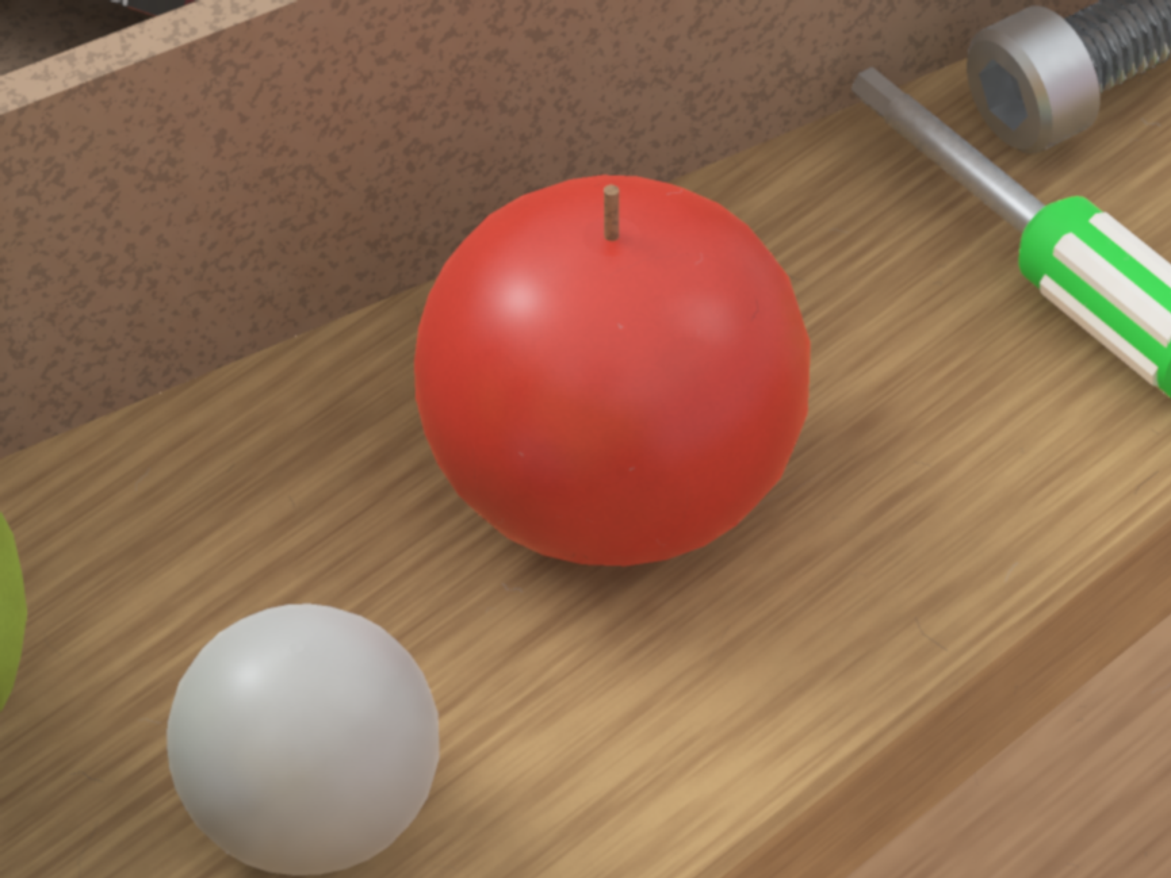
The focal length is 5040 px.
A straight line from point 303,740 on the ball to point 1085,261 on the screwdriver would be 0.184 m long.
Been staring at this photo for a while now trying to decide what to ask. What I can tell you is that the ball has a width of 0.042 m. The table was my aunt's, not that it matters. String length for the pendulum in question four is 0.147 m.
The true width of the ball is 0.042 m.
